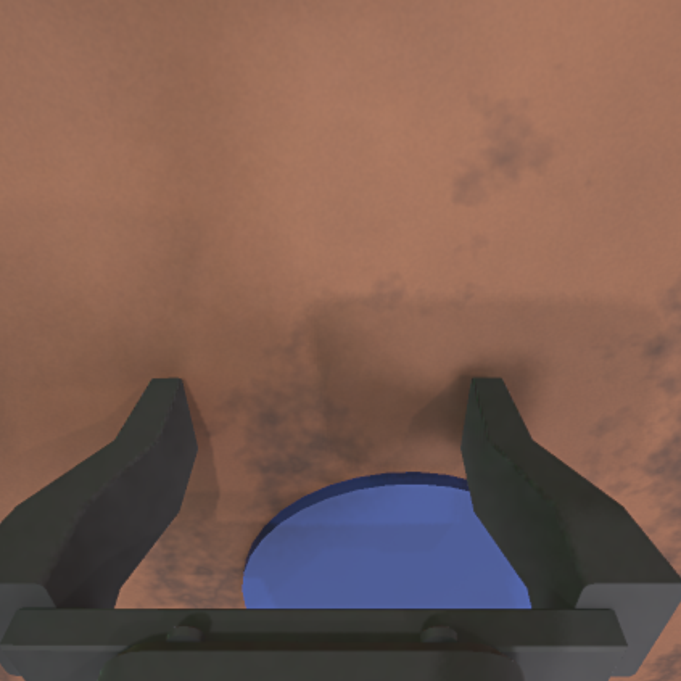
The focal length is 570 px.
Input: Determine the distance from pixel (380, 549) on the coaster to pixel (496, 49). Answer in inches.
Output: 4.6 in
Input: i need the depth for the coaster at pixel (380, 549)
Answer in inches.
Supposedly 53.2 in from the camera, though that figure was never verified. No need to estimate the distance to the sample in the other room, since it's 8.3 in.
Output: 5.8 in
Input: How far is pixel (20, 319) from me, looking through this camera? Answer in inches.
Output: 4.4 in
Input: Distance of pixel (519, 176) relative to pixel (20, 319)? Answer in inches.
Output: 3.8 in
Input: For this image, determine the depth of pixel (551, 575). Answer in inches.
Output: 3.6 in
